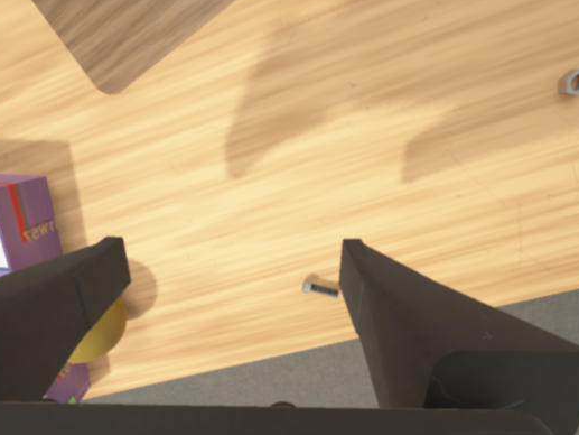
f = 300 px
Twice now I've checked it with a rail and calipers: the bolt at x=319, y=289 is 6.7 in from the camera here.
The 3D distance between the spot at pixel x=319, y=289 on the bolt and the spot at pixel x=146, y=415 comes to 5.4 in.
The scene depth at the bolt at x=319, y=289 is 6.7 in.
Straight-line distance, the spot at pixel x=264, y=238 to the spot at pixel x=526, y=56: 5.8 in.
